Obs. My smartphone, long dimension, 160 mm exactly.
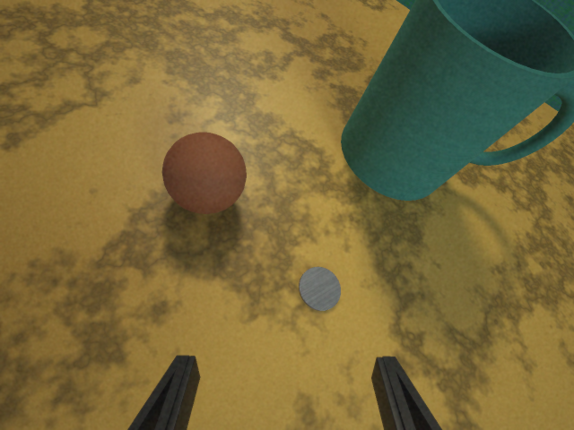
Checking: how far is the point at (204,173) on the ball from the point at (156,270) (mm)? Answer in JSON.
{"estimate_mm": 58}
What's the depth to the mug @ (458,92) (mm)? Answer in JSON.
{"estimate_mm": 143}
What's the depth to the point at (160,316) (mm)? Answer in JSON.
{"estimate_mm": 147}
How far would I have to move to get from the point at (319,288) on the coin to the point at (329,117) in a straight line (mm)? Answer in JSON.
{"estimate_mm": 140}
